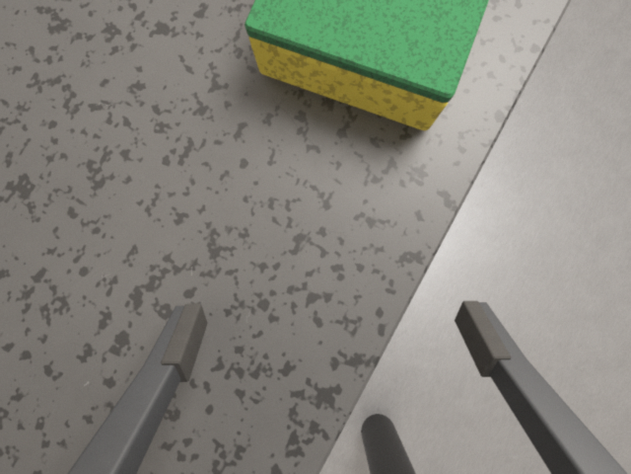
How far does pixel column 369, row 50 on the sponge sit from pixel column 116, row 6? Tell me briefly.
roughly 14.5 cm
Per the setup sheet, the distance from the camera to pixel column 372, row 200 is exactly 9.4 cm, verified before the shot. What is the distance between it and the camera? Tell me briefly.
9.4 cm, as you mentioned.
